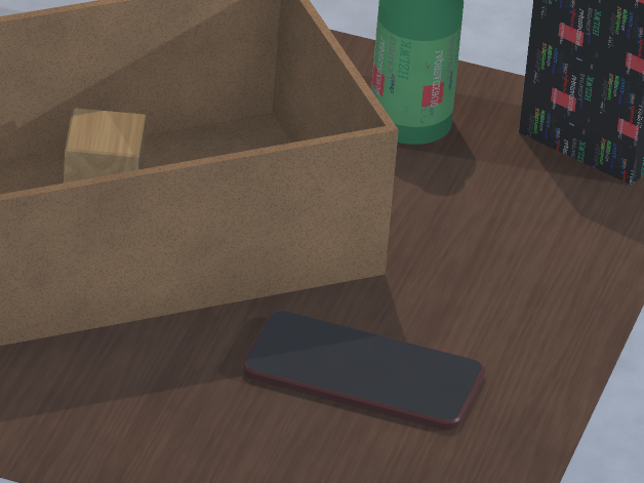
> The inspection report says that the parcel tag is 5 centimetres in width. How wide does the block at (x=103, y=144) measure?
5 centimetres
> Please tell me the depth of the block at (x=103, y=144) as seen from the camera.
340 centimetres
